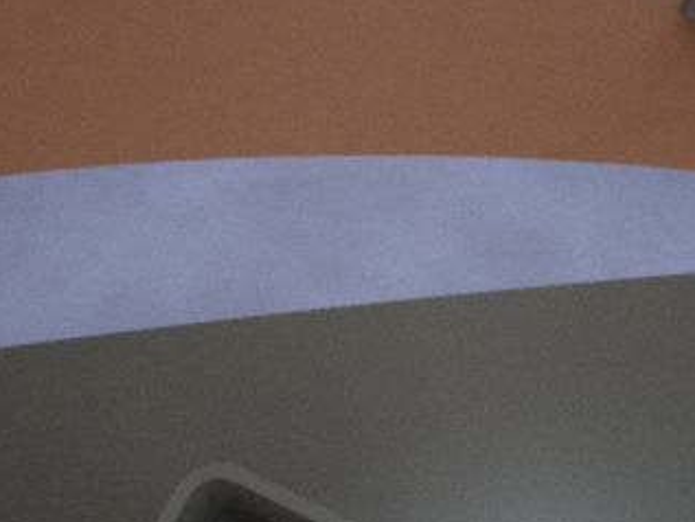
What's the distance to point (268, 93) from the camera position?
Roughly 1312 millimetres from the viewpoint.
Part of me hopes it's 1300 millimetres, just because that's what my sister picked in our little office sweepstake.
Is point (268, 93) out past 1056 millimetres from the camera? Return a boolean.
True
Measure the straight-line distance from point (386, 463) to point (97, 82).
Estimated: 1337 millimetres.
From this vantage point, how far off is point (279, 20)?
1446 millimetres.
